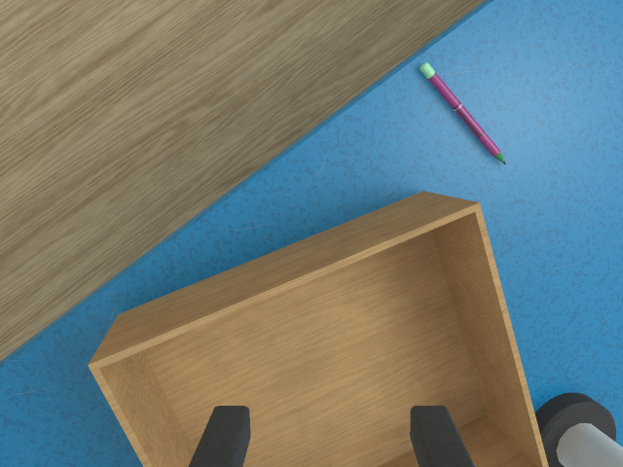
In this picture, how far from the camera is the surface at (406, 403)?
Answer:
It's about 399 millimeters away.
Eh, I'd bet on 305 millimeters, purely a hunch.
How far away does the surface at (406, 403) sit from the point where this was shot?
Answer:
Estimated at 399 millimeters.
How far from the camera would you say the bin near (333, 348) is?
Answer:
Somewhere near 375 millimeters.
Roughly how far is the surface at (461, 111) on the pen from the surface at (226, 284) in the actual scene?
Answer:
That's roughly 229 millimeters.
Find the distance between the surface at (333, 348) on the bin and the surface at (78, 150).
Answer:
Just about 762 millimeters.
